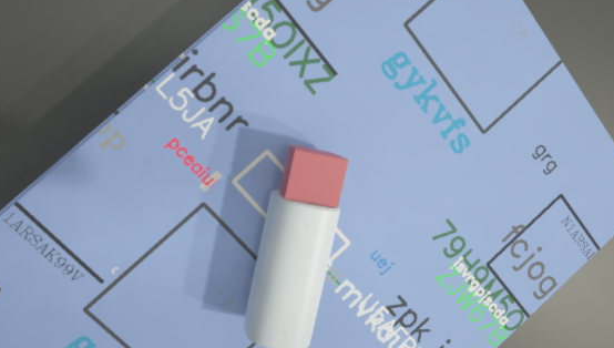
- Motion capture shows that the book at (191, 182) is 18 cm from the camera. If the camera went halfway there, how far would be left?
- 9 cm
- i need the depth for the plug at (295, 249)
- 16.8 cm
